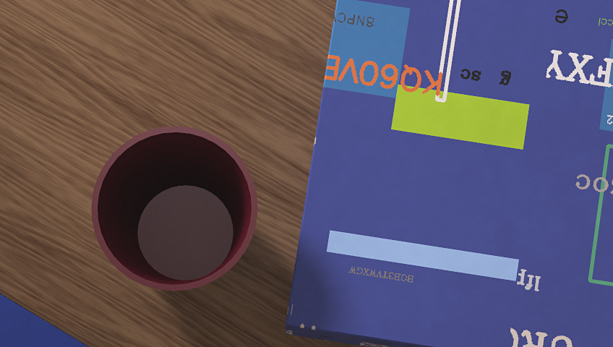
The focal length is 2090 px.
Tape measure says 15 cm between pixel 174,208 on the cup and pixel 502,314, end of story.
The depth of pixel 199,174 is 87.5 cm.
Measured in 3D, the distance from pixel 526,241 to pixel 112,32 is 20.4 cm.
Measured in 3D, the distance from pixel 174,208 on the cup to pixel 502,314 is 15 cm.
